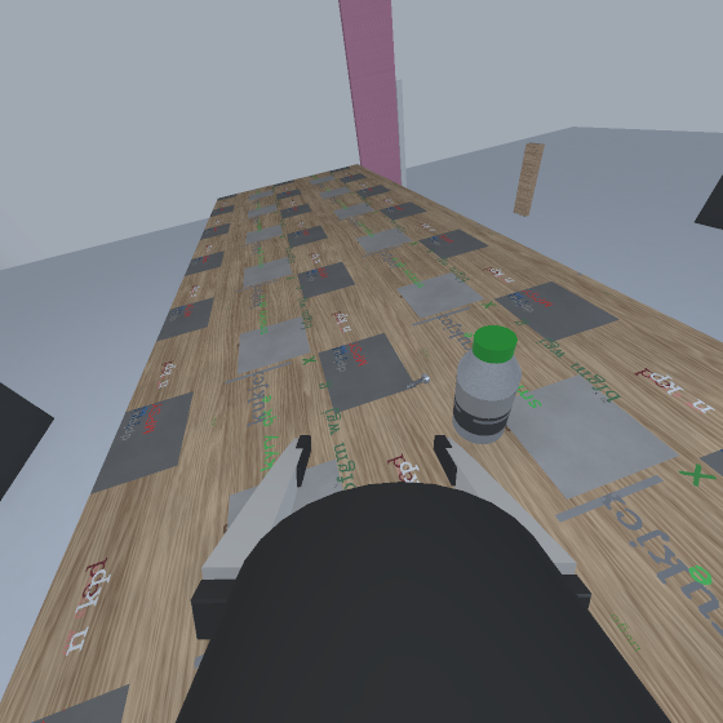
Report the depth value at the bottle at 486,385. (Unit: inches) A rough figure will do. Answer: 9 in.
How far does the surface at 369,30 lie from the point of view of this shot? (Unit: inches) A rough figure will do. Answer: 64 in.
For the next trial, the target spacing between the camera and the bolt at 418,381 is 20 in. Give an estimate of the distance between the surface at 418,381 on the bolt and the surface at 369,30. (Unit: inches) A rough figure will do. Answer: 90 in.
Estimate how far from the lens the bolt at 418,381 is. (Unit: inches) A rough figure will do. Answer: 13 in.
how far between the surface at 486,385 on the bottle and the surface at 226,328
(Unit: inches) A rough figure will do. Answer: 17 in.
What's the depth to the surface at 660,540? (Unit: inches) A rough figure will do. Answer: 8 in.
